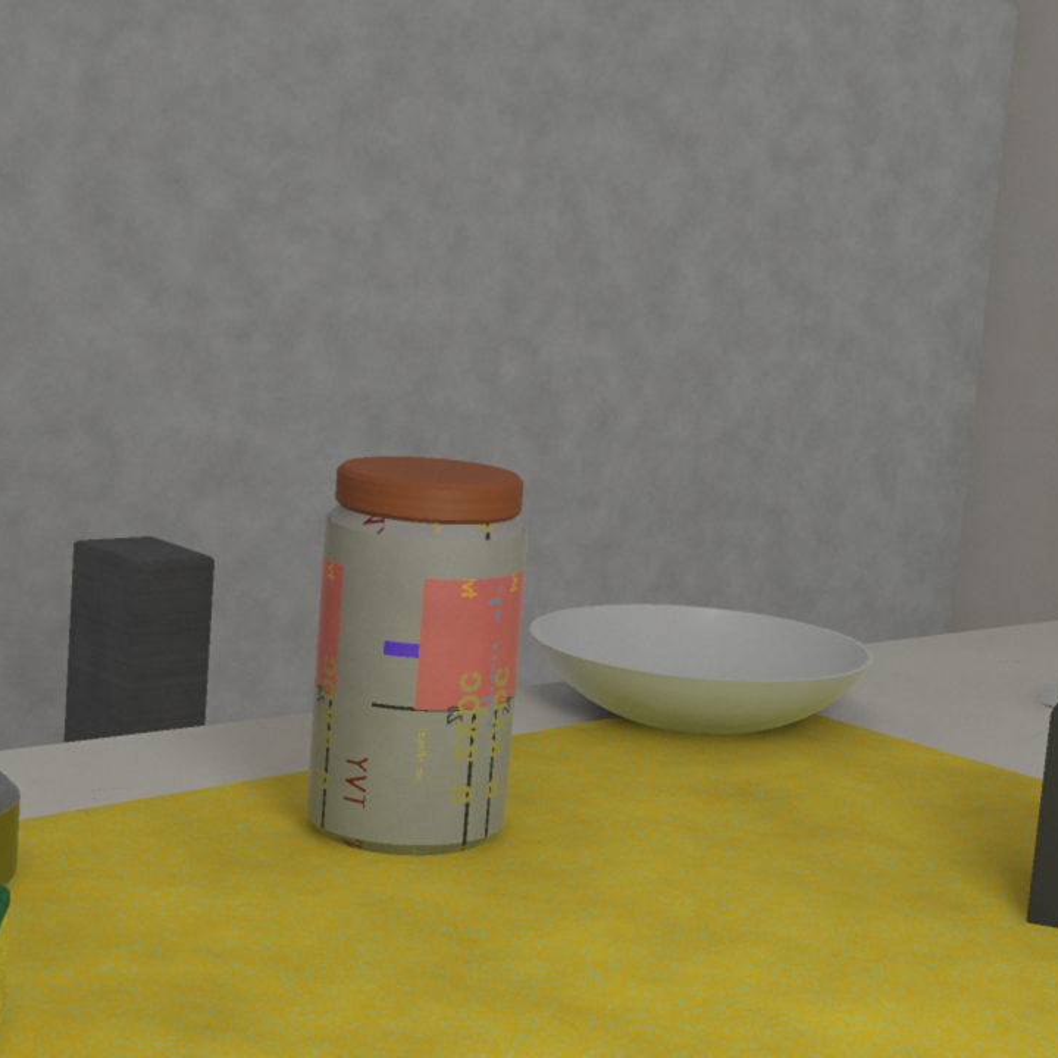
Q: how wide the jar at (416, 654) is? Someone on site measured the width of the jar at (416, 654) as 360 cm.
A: Roughly 7.3 cm. The 360 cm figure must have the wrong number or unit.
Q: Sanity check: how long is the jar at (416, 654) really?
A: Roughly 14.8 cm at its longest.
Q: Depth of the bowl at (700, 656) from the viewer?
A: Close to 120.1 cm.
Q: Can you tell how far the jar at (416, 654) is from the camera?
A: It's about 86.1 cm away.
